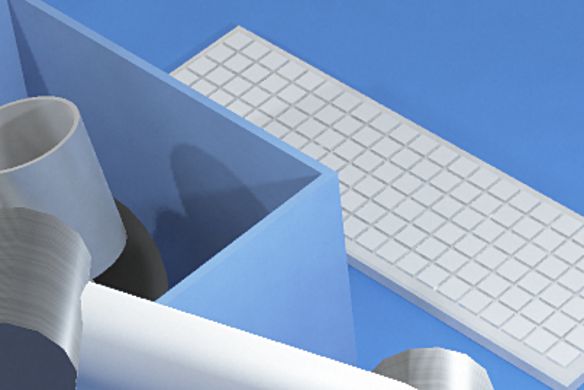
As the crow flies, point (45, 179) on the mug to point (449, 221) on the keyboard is 0.36 m.
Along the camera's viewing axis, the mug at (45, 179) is 1.44 m out.
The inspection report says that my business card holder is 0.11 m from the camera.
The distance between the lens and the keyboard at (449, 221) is 1.7 m.
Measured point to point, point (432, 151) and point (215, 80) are 0.18 m apart.
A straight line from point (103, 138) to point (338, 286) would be 0.22 m long.
